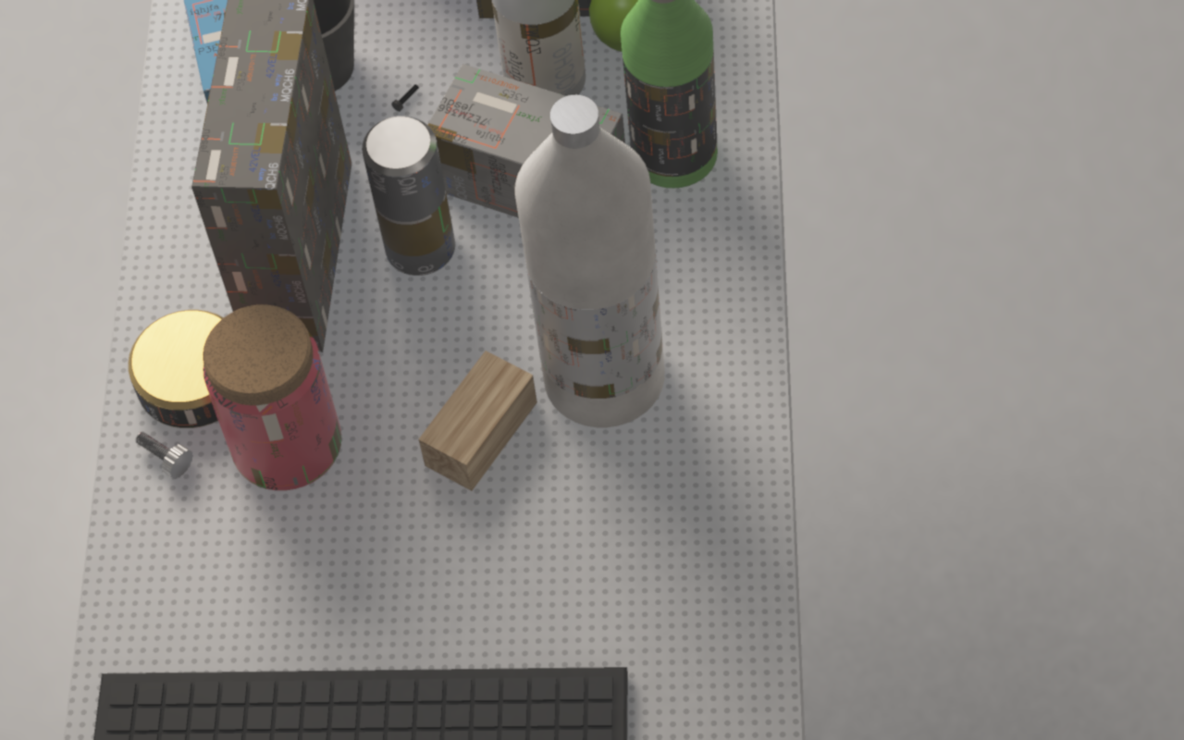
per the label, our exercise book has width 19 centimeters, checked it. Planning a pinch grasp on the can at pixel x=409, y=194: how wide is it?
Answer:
5 centimeters
